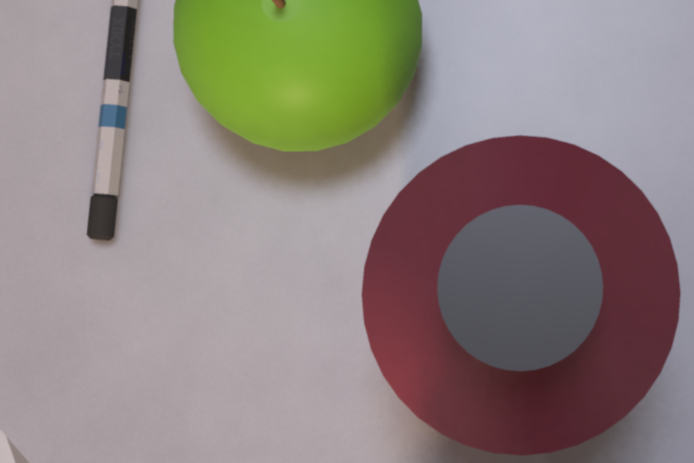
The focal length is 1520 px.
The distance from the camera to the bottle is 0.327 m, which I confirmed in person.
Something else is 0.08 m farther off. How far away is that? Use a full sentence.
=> It works out to 0.407 m.
